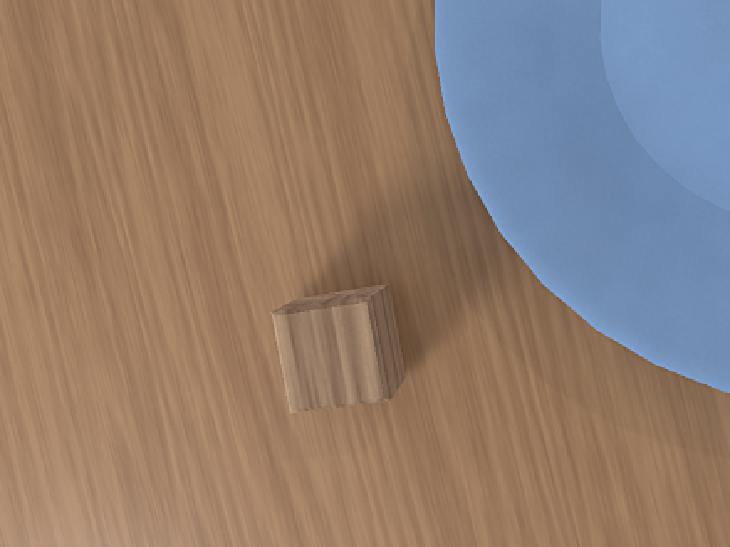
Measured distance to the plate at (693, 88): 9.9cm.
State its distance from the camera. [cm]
9.9 cm

